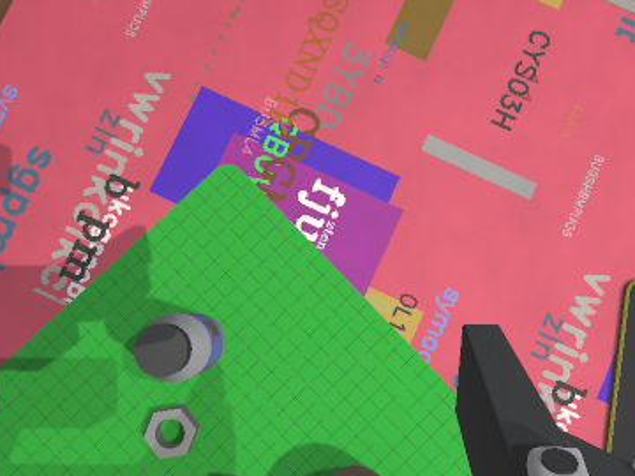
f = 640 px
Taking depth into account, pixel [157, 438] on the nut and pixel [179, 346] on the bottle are 5 inches apart.
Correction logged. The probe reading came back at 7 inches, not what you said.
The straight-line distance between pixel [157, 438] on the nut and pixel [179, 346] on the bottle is 7 inches.
